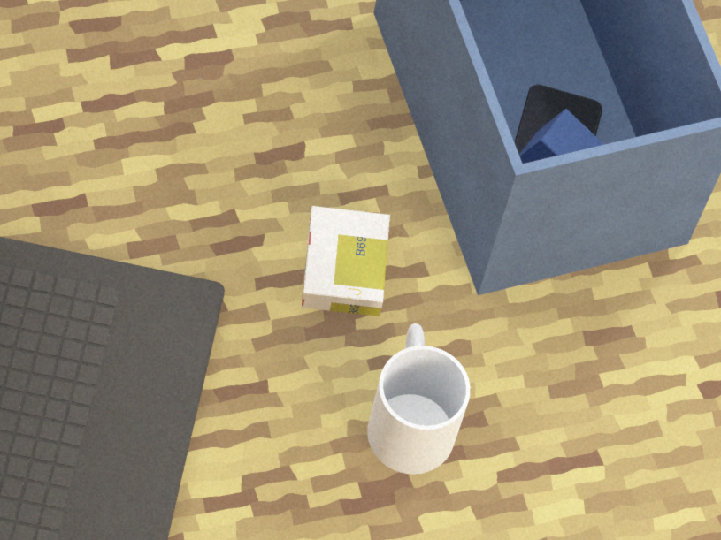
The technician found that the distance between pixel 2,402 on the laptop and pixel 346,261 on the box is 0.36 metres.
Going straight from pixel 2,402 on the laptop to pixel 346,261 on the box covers 0.36 metres.
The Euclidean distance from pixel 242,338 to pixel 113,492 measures 0.21 metres.
